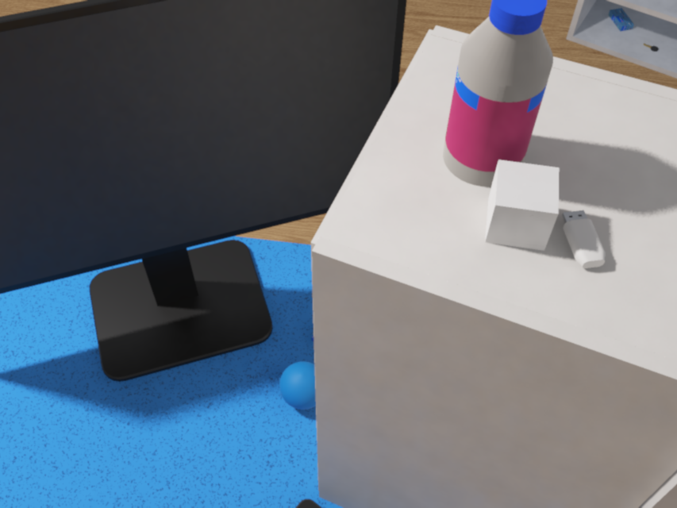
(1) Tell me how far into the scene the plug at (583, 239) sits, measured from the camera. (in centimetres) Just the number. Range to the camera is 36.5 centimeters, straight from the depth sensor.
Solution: 36.5
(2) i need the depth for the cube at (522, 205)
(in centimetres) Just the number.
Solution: 35
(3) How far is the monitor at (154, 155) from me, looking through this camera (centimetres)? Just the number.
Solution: 58.7
